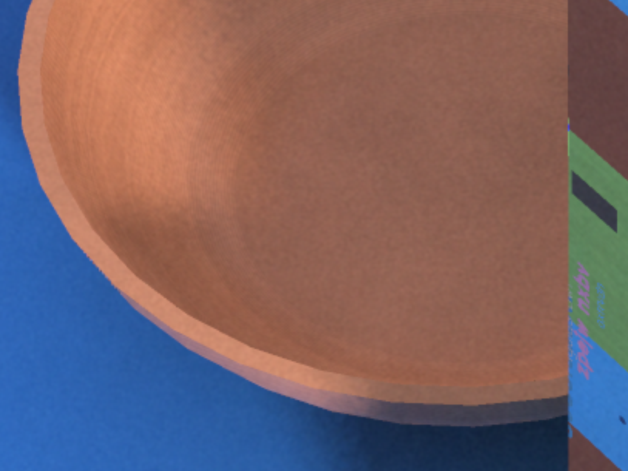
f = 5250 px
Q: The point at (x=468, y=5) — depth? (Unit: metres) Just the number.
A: 0.745
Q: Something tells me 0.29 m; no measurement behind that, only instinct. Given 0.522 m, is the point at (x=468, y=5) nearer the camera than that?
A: no
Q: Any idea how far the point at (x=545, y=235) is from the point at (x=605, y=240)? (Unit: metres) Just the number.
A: 0.209
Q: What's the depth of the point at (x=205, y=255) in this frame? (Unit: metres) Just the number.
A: 0.714
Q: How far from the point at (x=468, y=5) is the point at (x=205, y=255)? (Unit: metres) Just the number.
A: 0.06
